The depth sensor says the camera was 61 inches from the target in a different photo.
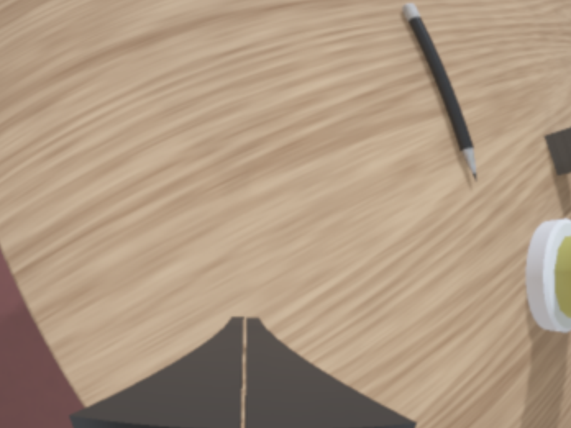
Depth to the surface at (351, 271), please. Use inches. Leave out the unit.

7.3

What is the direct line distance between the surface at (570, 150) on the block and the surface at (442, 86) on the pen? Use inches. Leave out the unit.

5.6

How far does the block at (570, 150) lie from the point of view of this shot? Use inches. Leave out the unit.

9.6

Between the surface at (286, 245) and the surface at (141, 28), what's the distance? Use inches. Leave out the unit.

5.7

